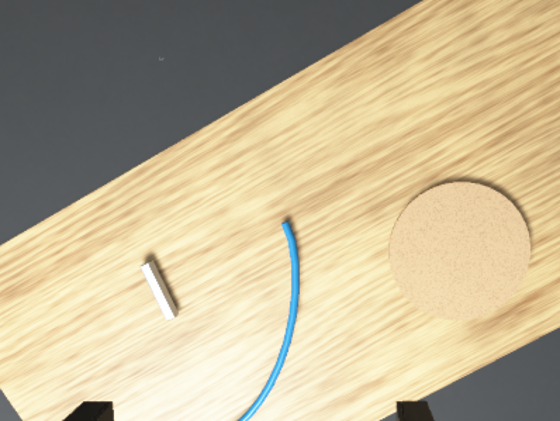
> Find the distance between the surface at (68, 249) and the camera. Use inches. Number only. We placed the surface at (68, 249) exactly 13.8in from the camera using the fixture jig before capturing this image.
13.8
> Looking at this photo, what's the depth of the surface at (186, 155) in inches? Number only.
13.3
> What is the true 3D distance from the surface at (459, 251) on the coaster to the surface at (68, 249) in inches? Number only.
8.1
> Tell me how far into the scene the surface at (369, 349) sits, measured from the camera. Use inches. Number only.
13.5
